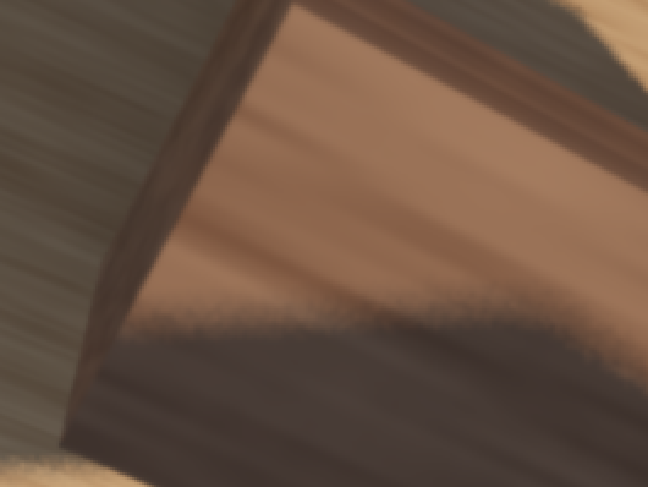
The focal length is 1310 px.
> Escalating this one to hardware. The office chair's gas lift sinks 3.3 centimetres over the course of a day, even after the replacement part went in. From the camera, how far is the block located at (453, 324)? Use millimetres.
114
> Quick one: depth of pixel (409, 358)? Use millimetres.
115
